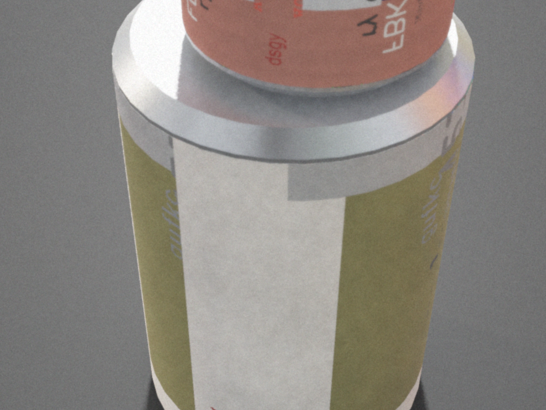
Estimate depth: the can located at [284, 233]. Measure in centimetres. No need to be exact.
18 cm or so.
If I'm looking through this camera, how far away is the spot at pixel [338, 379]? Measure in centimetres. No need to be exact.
It's roughly 22 cm from the lens.
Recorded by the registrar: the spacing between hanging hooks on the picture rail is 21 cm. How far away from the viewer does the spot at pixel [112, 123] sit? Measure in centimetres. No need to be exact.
Somewhere near 35 cm.
